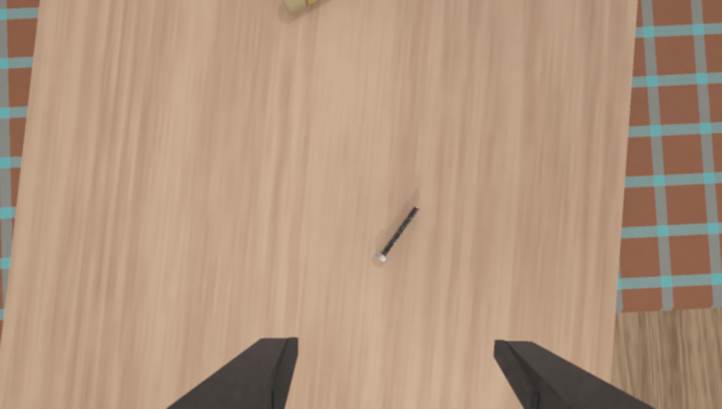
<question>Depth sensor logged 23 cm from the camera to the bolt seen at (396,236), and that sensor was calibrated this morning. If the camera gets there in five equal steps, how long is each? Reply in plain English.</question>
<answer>That comes to 4.6 cm.</answer>
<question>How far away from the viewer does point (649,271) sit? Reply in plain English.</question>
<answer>In camera coordinates, point (649,271) has a depth of 23.5 cm.</answer>
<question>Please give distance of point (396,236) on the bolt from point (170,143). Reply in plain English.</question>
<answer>In the real scene, point (396,236) on the bolt and point (170,143) are separated by 11.9 cm, point to point.</answer>
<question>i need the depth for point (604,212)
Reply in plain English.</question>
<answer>The distance from the camera to point (604,212) is 23.5 cm.</answer>
